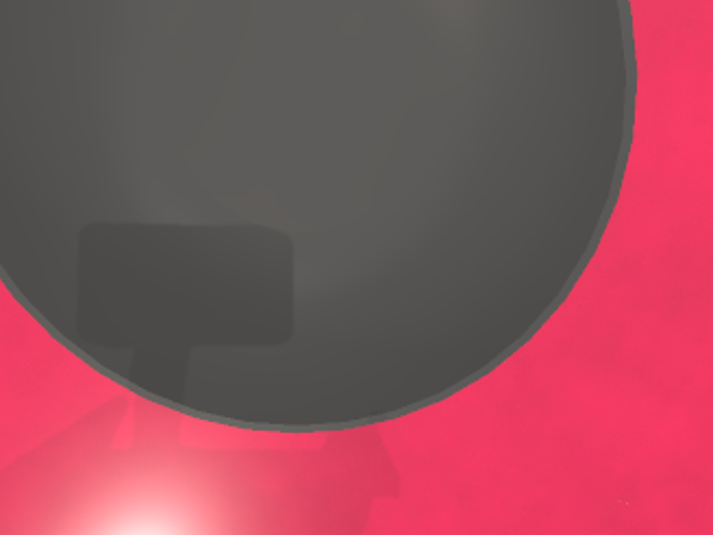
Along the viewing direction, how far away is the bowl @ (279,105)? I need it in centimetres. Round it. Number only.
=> 25
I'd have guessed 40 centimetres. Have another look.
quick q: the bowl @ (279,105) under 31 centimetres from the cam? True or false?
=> true
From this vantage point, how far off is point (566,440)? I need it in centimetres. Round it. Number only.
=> 30
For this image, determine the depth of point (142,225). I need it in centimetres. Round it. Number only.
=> 26
